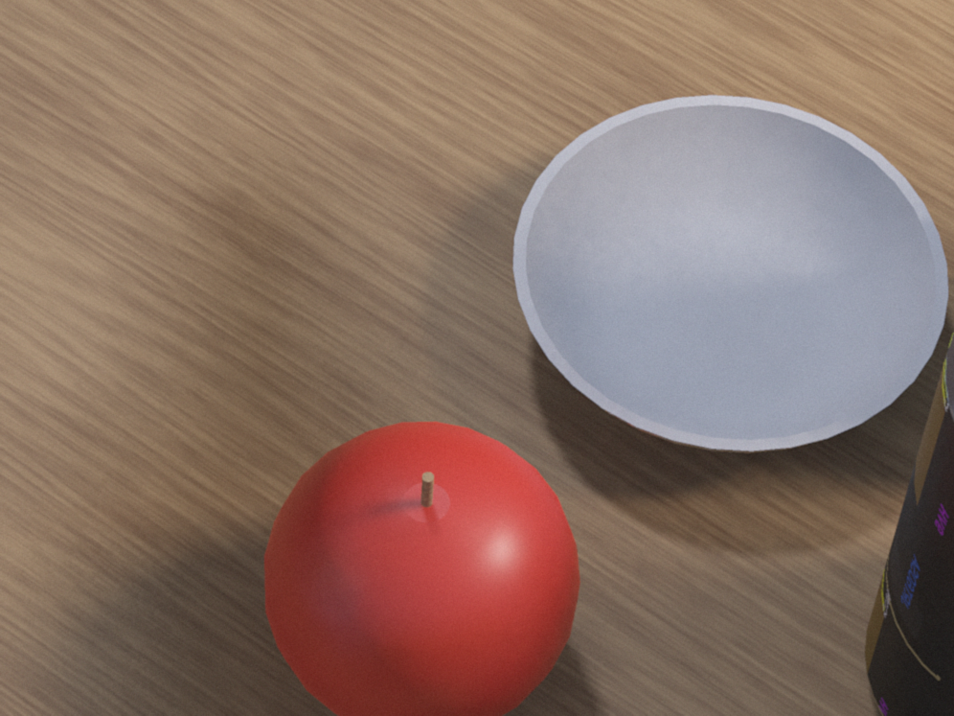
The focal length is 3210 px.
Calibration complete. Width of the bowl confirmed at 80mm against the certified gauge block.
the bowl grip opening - 80mm
